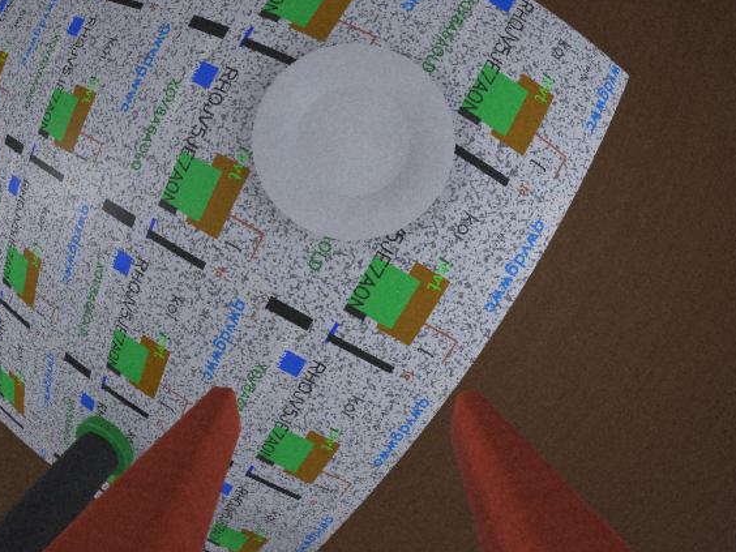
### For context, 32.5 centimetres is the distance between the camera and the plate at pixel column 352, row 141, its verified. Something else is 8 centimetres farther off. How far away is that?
It works out to 40.5 centimetres.

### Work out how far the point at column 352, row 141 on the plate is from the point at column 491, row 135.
It comes to 12.8 centimetres.

